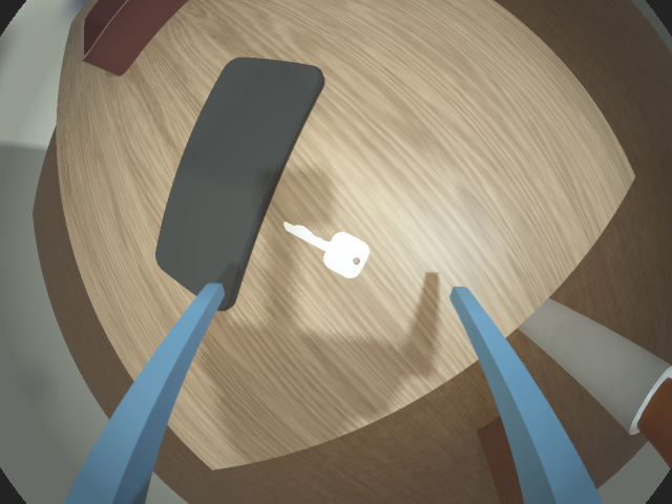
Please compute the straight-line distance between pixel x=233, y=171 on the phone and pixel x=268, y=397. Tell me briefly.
A straight line from pixel x=233, y=171 on the phone to pixel x=268, y=397 would be 15.1 centimetres long.
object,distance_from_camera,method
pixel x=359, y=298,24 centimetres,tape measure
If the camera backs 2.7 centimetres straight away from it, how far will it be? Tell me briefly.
That would be 26.7 centimetres.
